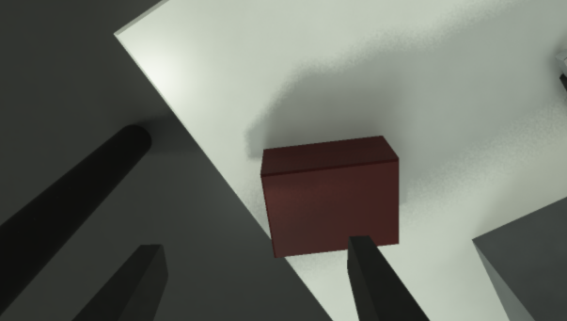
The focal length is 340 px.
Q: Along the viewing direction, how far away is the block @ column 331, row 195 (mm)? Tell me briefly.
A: About 161 millimetres from the camera.
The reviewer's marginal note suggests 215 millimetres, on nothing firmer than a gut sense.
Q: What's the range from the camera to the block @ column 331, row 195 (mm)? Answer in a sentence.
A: It's 161 millimetres away.
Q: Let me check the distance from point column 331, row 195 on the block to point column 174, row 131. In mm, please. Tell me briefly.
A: About 844 millimetres, straight-line.
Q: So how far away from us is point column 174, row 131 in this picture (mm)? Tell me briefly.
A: Roughly 937 millimetres.
